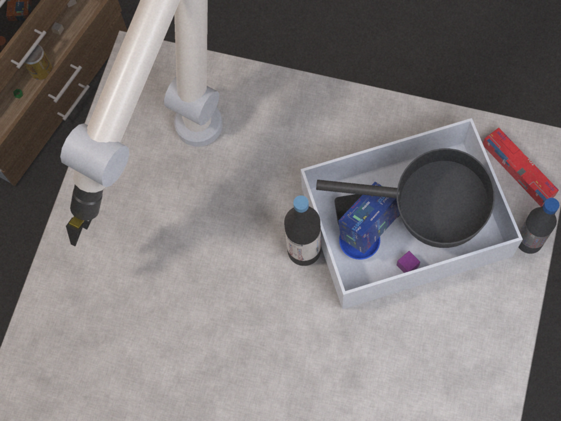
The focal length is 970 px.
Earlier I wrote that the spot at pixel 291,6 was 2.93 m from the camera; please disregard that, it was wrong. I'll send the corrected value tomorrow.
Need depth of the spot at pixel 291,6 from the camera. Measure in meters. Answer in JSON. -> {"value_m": 3.32}
